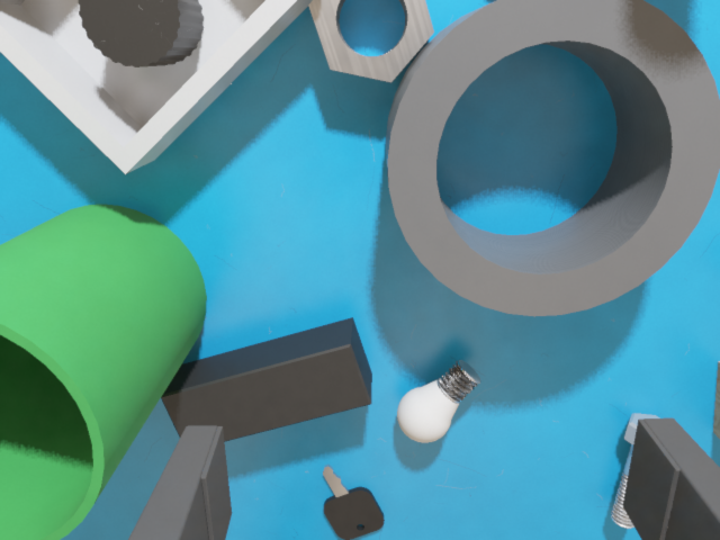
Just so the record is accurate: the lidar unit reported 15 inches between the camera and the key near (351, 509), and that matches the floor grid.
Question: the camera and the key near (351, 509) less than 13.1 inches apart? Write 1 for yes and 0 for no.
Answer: 0

